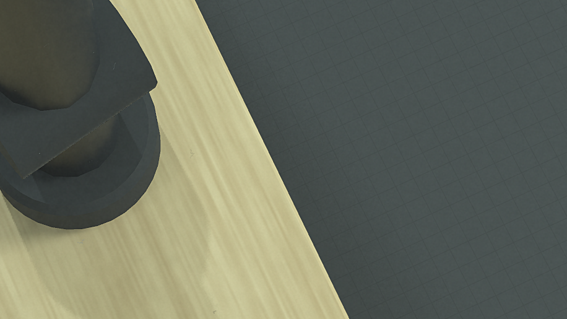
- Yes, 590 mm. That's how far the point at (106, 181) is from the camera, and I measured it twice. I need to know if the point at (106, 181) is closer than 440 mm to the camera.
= no
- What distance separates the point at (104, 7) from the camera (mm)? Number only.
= 517
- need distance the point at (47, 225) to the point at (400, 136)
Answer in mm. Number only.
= 702
